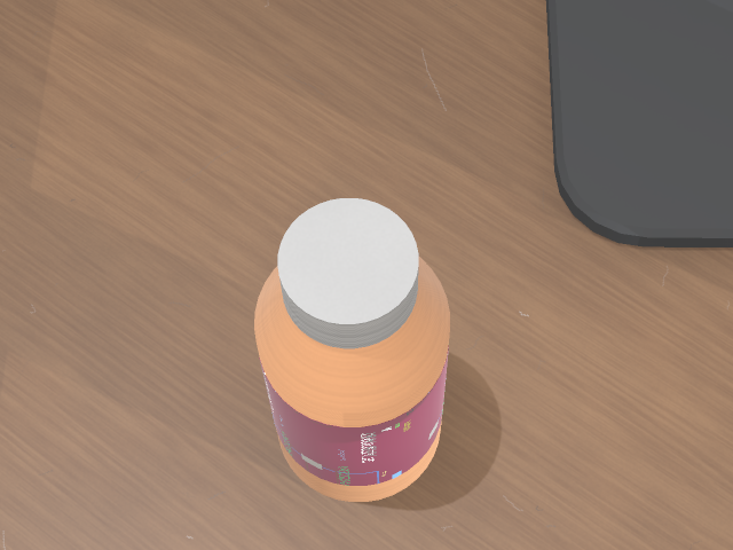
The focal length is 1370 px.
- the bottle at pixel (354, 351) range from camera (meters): 0.3
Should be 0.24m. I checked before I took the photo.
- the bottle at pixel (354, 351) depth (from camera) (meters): 0.24
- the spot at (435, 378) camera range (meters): 0.26
